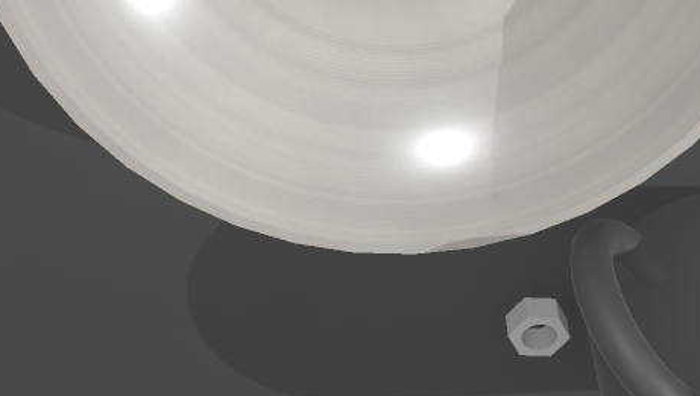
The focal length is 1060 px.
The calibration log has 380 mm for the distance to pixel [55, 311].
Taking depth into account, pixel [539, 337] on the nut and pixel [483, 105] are 111 mm apart.
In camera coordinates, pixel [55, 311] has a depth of 380 mm.
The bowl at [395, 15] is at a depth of 296 mm.
